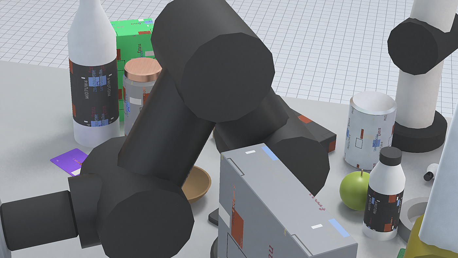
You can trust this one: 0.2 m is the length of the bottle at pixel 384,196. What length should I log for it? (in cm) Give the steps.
Real size ≈ 20.0 cm (your figure)
No estimate is needed, so the answer is 20.0 cm.
